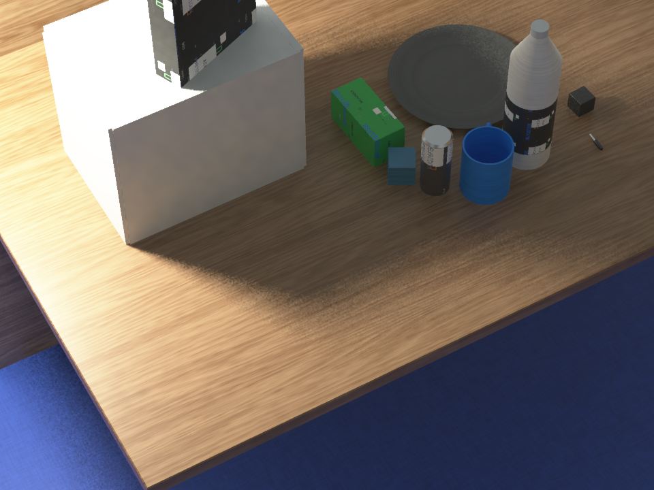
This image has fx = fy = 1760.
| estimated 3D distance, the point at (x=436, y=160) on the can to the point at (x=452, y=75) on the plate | 31 centimetres |
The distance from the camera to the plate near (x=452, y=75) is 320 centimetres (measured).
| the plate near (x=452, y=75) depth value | 320 centimetres |
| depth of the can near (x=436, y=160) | 295 centimetres |
